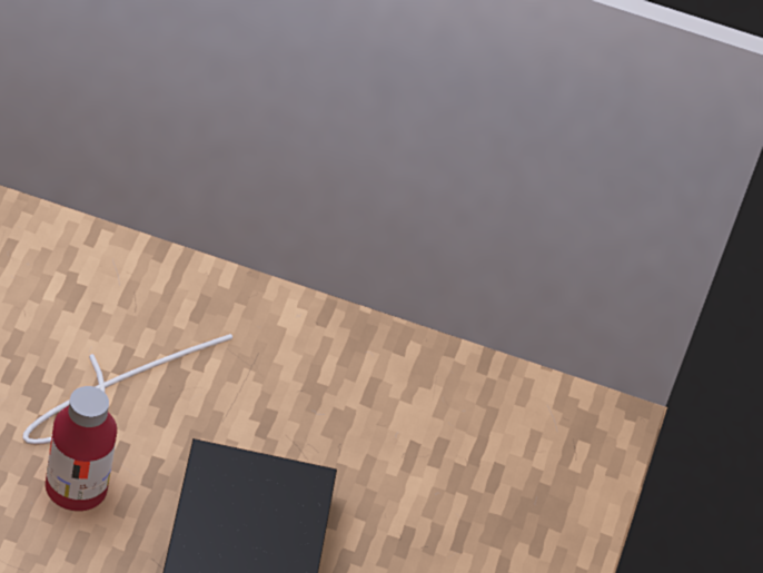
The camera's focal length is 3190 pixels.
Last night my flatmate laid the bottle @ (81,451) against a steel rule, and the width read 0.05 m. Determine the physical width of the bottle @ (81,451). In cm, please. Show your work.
Real size = 5.0 cm (your figure)
Answer: 5.0 cm
